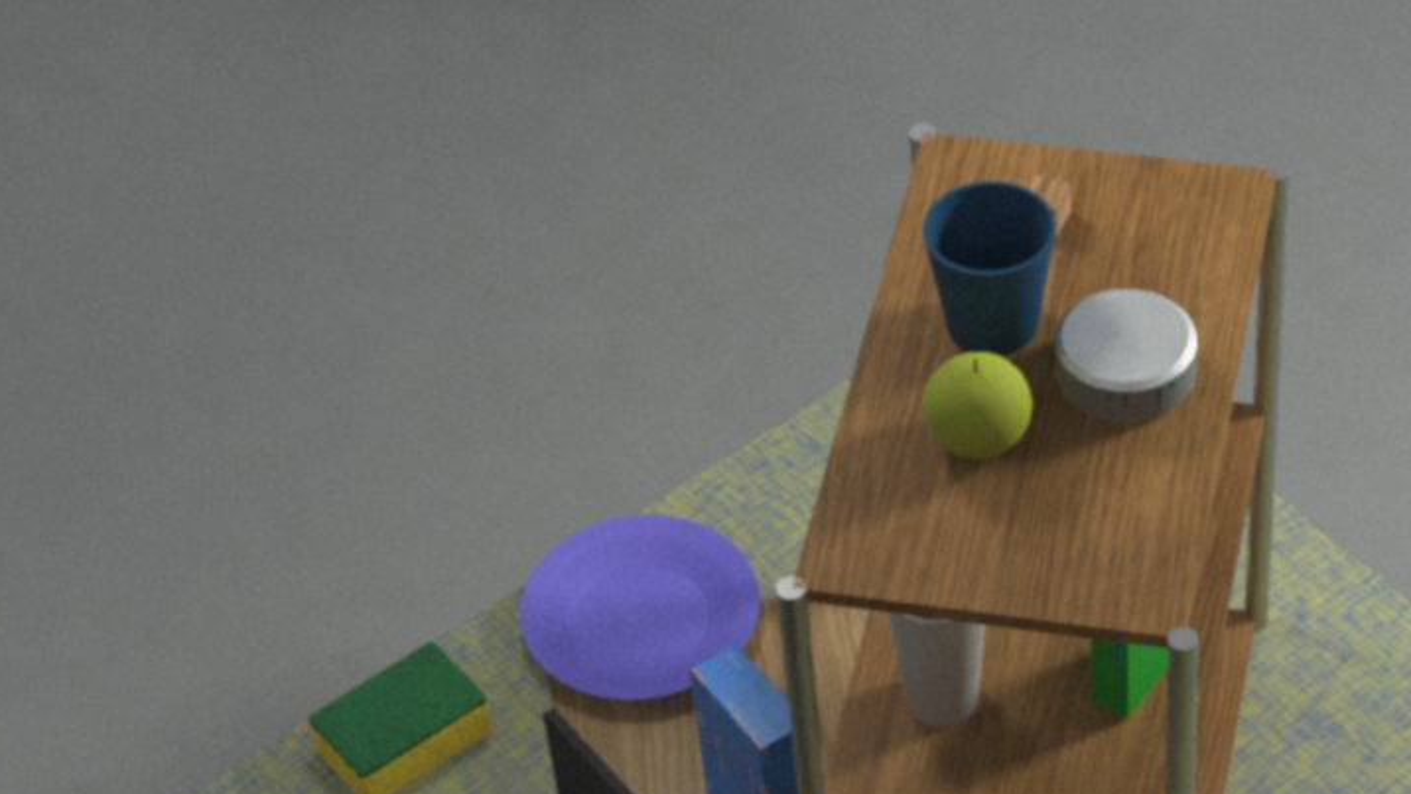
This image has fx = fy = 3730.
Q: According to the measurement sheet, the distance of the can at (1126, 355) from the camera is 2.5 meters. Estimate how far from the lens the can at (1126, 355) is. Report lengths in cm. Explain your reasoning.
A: Depth ~ 250.0 cm (your figure)
No estimate is needed, so the answer is 250.0 cm.
